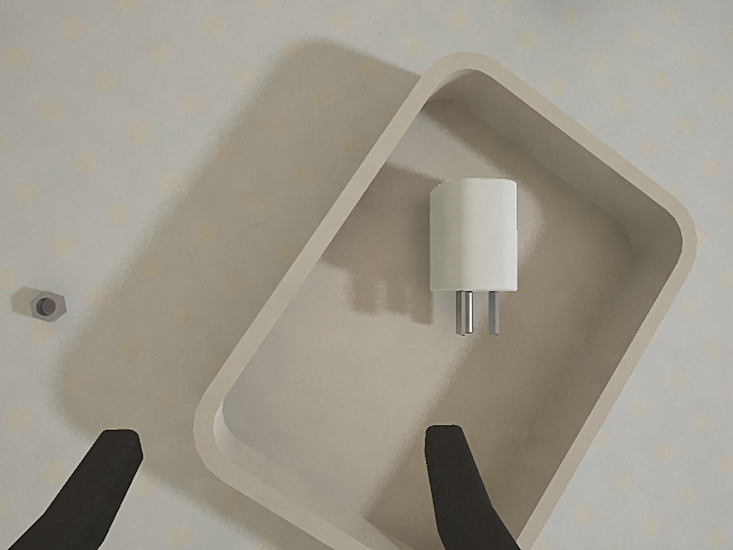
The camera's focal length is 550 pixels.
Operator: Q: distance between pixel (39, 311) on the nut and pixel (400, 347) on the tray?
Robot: 132 mm.
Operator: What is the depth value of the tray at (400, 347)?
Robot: 215 mm.
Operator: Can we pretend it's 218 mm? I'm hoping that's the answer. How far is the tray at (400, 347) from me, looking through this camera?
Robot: 215 mm.
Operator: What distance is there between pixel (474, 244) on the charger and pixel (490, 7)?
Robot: 112 mm.
